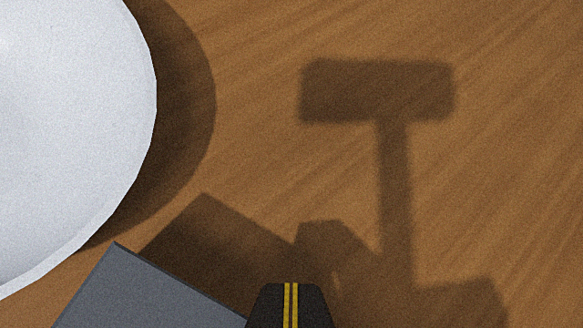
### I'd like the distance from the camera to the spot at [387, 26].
26.2 centimetres

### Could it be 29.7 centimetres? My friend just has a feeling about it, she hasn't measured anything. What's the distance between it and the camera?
26.2 centimetres

